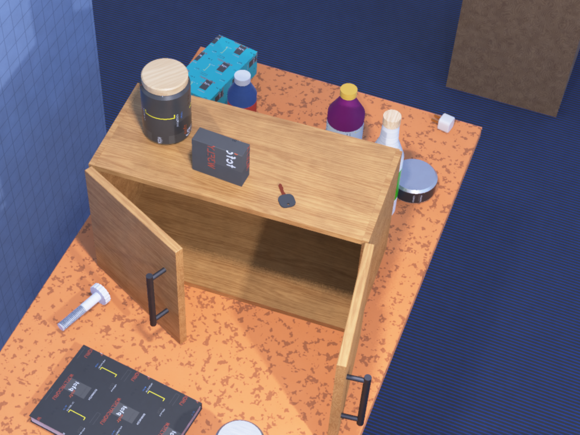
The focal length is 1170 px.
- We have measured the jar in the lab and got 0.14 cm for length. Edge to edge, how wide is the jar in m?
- around 0.08 m
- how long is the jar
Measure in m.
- Roughly 0.14 m. The 0.14 cm figure must have the wrong number or unit.
